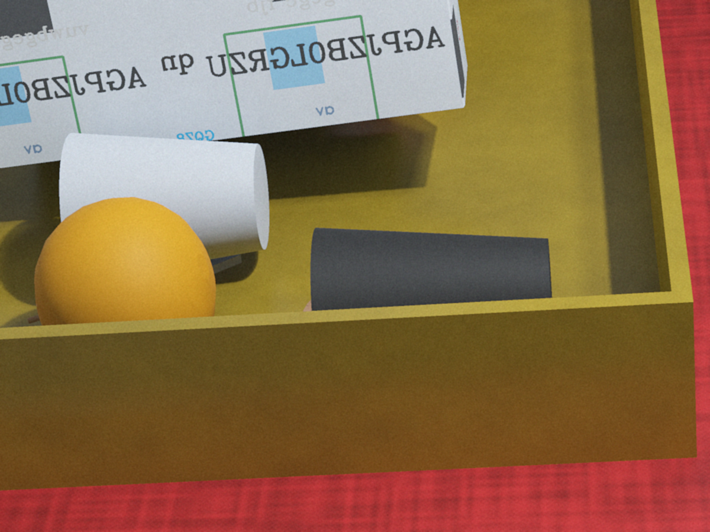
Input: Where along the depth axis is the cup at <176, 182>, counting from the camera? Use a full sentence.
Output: The distance from the camera to the cup at <176, 182> is 100.6 cm.
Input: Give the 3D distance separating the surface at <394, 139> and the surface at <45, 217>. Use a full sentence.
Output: The 3D distance between the surface at <394, 139> and the surface at <45, 217> comes to 17.4 cm.
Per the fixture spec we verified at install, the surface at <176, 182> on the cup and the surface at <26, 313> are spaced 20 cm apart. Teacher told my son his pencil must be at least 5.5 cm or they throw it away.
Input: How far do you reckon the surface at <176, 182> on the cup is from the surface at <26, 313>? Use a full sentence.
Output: From the surface at <176, 182> on the cup to the surface at <26, 313> it is 20 cm.
